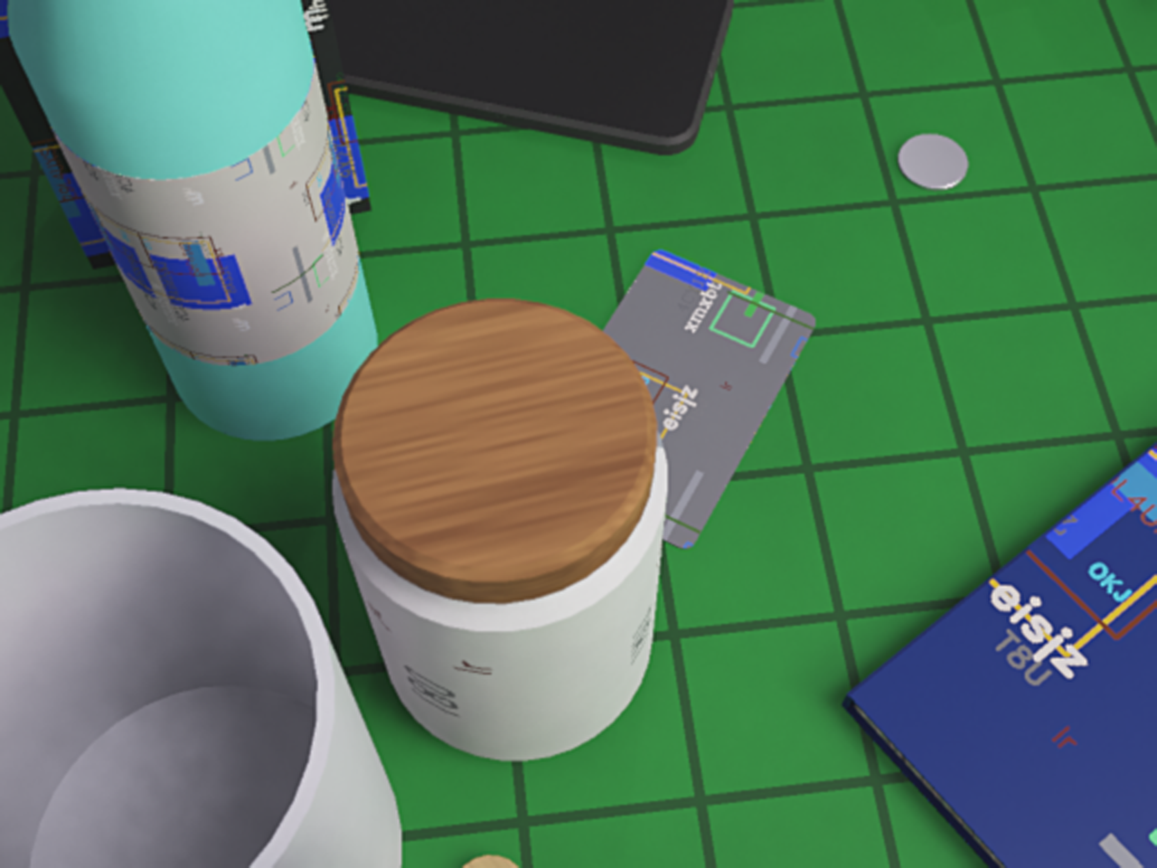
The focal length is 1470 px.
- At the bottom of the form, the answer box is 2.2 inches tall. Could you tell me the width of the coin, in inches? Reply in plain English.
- 0.8 inches wide.
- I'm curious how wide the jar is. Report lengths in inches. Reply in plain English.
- I'd estimate 2.6 inches.
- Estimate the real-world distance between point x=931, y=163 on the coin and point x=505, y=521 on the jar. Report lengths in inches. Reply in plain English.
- About 9.5 inches.
